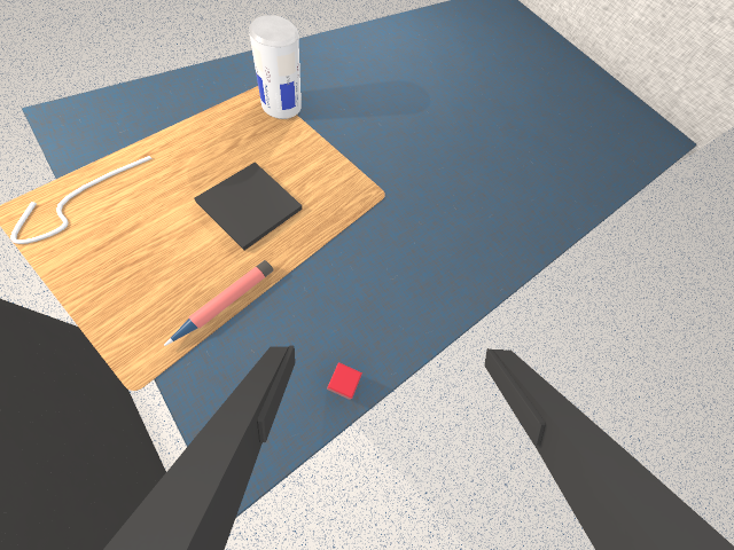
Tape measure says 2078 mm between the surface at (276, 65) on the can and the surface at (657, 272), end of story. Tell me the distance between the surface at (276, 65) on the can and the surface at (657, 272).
2078 mm.
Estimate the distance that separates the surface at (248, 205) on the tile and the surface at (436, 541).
1208 mm.
